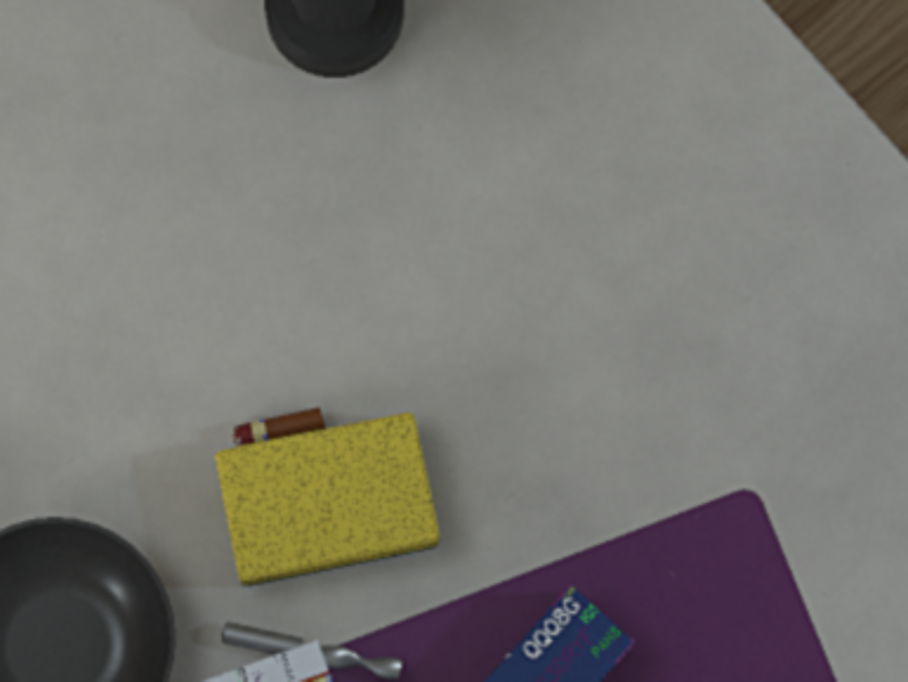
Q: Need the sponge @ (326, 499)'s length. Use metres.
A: 0.11 m.
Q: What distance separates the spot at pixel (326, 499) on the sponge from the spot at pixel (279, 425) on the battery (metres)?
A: 0.05 m.
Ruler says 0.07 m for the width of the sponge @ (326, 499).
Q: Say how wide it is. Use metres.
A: 0.07 m.
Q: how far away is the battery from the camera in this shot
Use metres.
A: 1.79 m.
